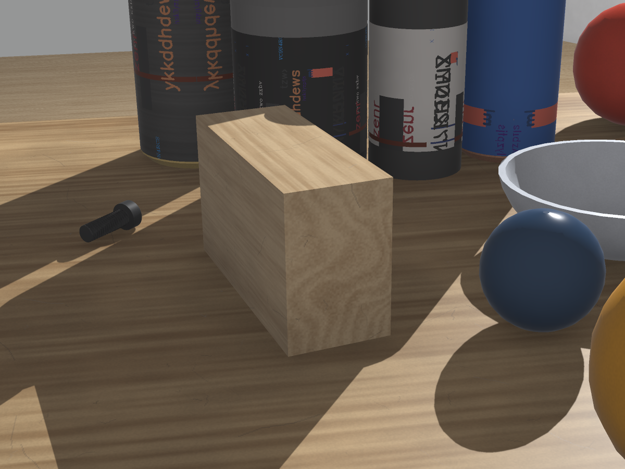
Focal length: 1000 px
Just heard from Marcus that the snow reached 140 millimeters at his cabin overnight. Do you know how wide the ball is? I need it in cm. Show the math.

Distance from the camera: about 33.8 cm
Edges: (479, 270), (605, 270)
Size in the image = 605 - 479 = 126 px
Actual size = distance from the camera * size in the image / focal length = 33.8 * 126 / 1000 = 4.3 cm
